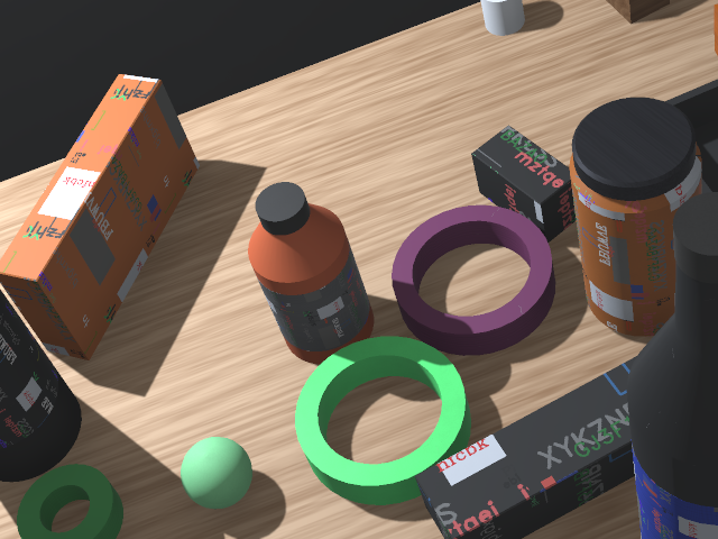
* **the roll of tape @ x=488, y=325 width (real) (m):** 0.1
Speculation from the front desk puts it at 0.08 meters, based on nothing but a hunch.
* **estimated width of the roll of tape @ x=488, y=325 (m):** 0.1
